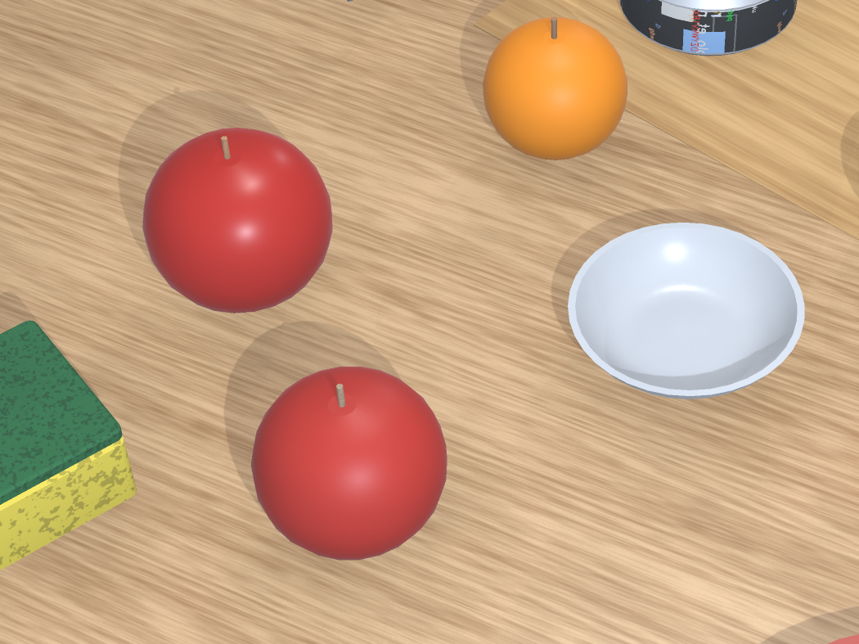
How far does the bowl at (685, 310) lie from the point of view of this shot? 88.3 centimetres.
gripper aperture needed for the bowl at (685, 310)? 9.5 centimetres.
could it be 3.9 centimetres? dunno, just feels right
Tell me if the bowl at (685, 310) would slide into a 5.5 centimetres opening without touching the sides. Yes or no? No.
